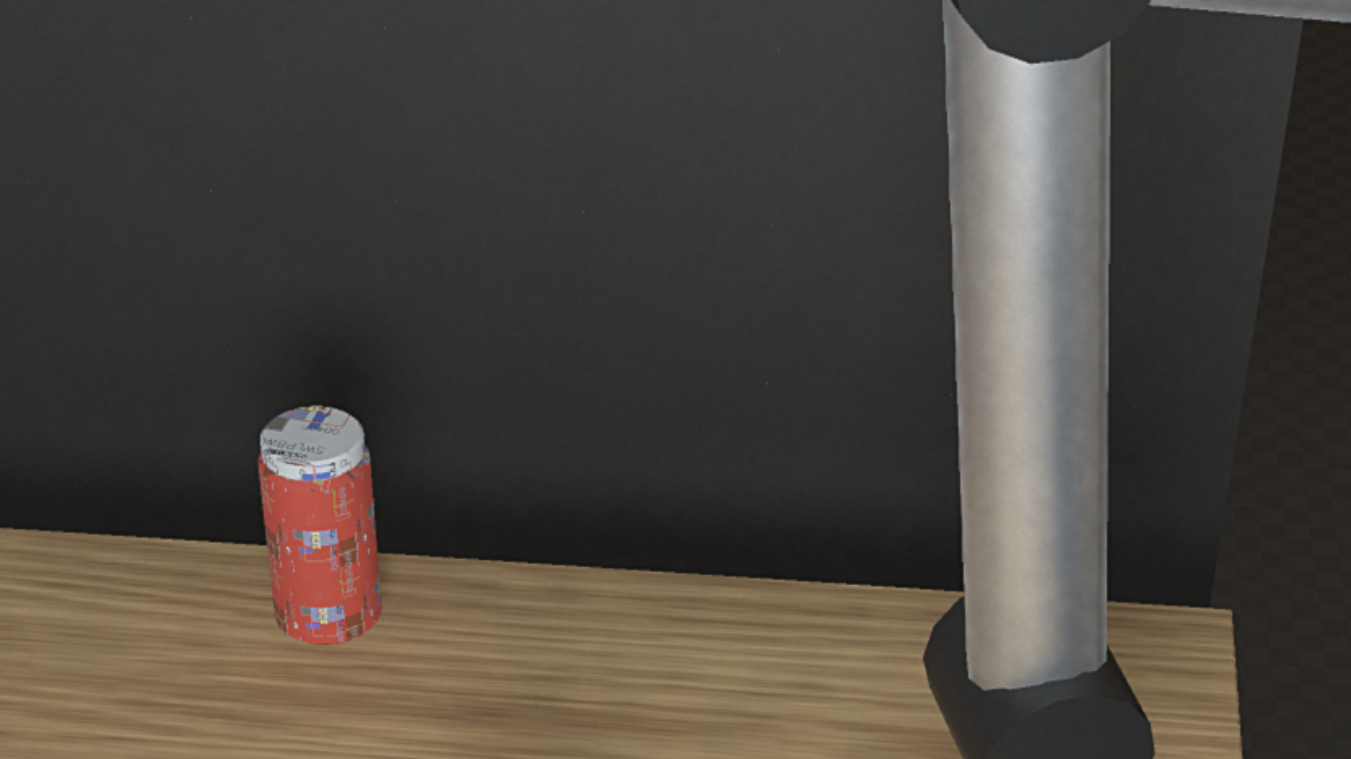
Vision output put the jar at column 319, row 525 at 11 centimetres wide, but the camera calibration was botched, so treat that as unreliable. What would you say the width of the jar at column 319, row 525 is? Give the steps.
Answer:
Depth ≈ 187.1 cm
Edges: (265, 530), (374, 521)
Span in pixels = sqrt((374 - 265)^2 + (530 - 521)^2) = 109 px
Focal length ≈ 2890 px
Real span = depth * span in pixels / focal length = 187.1 * 109 / 2890 = 7.1 cm
